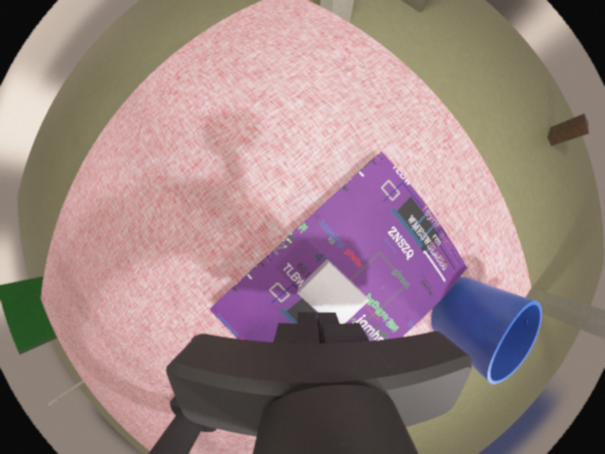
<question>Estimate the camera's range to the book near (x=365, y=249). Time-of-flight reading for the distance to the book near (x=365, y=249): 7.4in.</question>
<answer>7.4in</answer>
